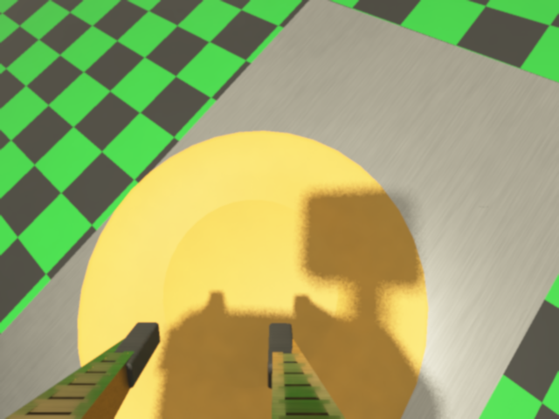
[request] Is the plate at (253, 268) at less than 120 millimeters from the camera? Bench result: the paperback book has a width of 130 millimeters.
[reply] No
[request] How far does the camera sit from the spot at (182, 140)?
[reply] 230 millimeters
